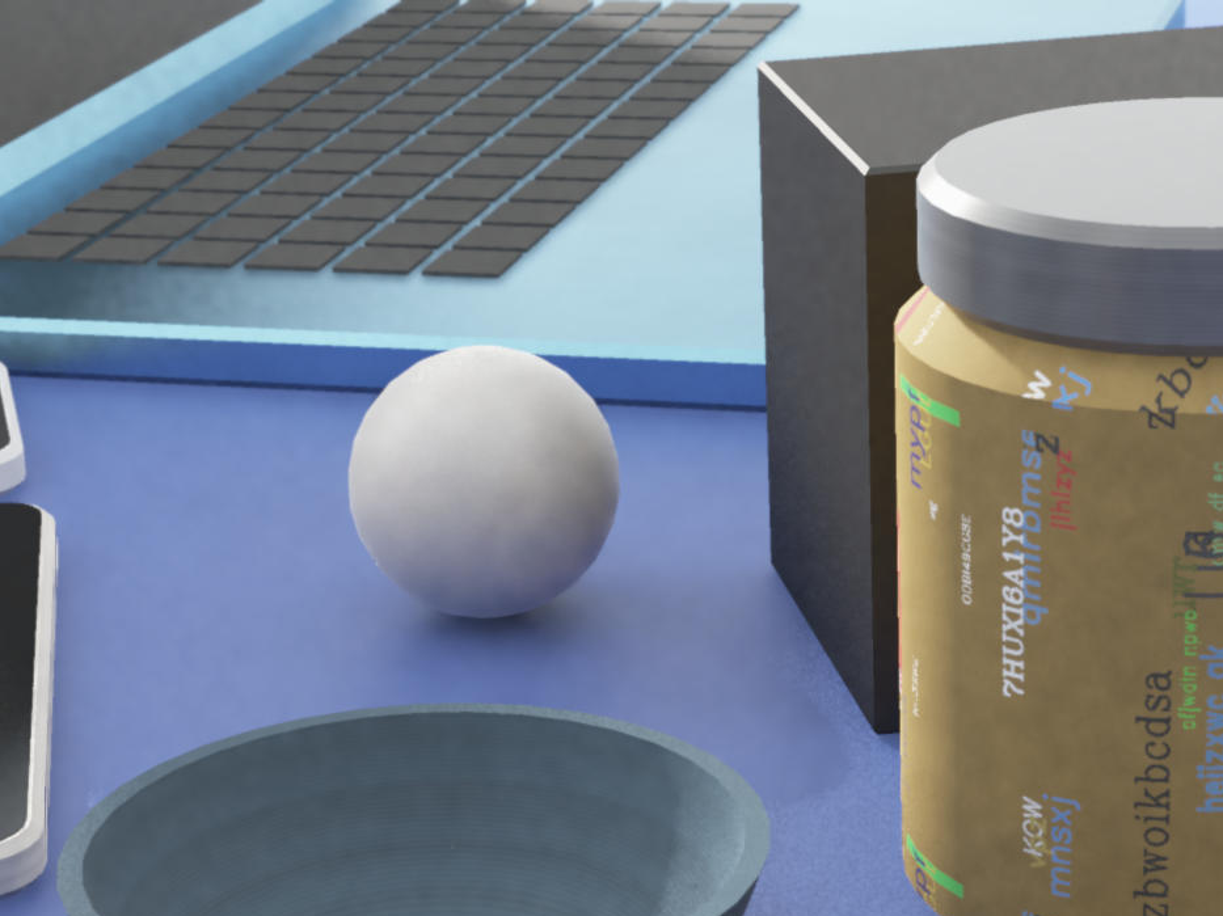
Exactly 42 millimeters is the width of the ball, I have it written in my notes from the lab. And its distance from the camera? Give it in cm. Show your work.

Physical size = 4.2 cm, as given
Edge pixels: (349, 482), (619, 482)
Size in pixels = 619 − 349 = 270 px
Focal length ≈ 3510 px
Depth = focal length × physical size / size in pixels = 3510 × 4.2 / 270 = 54.6 cm
